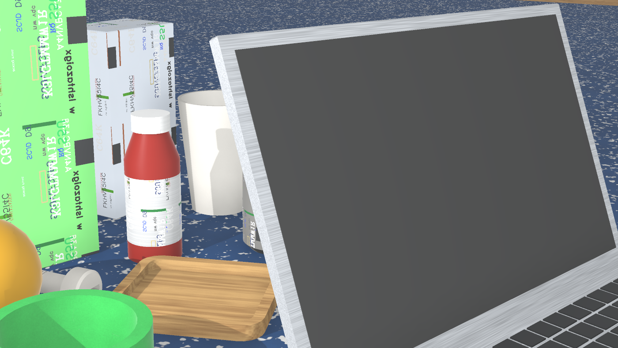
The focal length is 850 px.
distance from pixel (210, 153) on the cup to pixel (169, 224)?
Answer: ~112 millimetres
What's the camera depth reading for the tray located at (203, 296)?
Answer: ~607 millimetres
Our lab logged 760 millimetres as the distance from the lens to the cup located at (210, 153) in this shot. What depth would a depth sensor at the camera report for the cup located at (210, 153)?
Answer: 760 millimetres
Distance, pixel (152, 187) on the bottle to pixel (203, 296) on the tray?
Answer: ~99 millimetres
